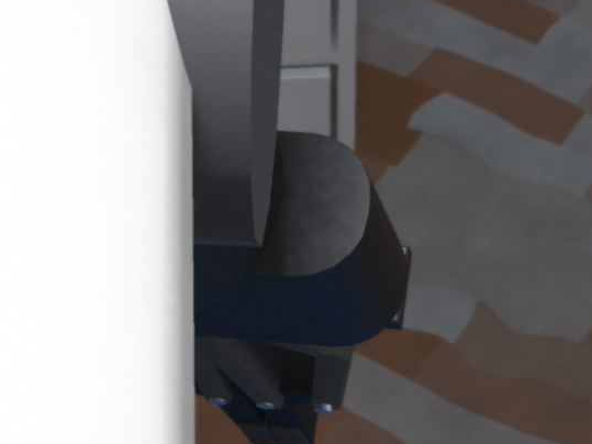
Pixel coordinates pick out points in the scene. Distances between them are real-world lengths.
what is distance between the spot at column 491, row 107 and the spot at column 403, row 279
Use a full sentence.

Between the spot at column 491, row 107 and the spot at column 403, row 279, the distance is 1877 mm.

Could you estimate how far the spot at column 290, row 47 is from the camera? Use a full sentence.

Seen from the camera, the spot at column 290, row 47 lies at a depth of 2317 mm.

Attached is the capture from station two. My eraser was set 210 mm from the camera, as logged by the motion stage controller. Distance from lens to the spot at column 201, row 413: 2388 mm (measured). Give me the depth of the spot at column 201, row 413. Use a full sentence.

The spot at column 201, row 413 sits 2388 mm from the camera.

